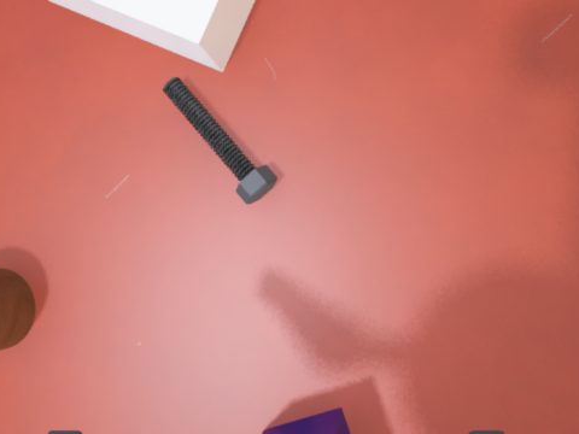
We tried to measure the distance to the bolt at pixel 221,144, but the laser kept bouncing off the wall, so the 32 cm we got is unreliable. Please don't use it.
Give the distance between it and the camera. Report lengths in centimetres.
24.7 cm.
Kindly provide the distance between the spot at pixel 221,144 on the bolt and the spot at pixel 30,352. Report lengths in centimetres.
13.7 cm.
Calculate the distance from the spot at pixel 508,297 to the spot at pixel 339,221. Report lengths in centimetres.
7.5 cm.
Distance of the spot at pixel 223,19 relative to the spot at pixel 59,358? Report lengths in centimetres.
17.3 cm.
